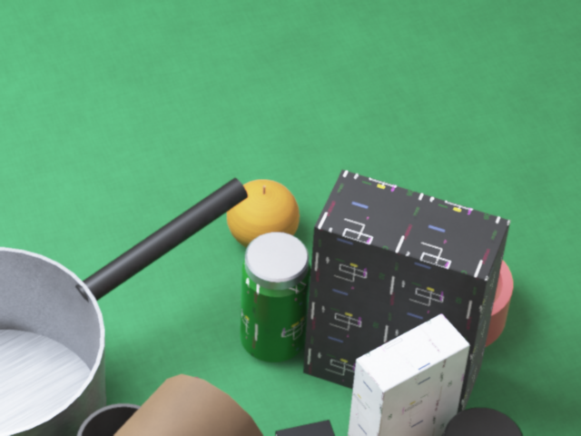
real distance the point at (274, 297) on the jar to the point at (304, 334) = 9 centimeters
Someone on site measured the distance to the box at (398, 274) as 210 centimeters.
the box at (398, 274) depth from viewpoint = 210 centimeters
